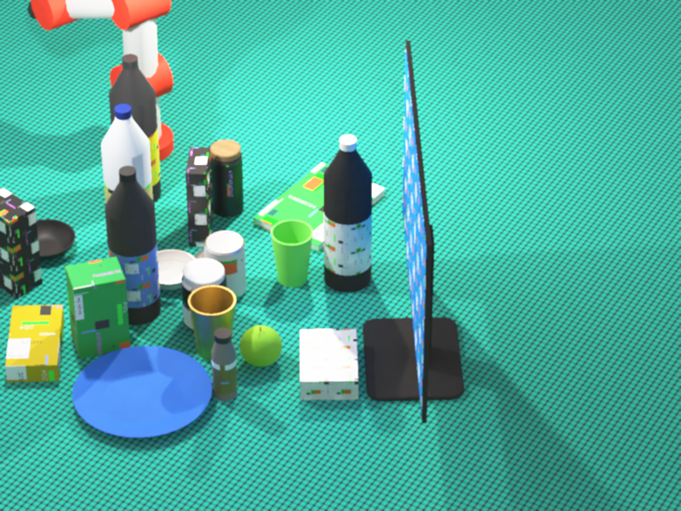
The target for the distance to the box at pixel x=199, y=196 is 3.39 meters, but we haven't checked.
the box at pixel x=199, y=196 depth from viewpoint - 4.32 meters
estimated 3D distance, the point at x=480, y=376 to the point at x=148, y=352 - 0.59 meters
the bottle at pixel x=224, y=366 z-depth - 4 meters
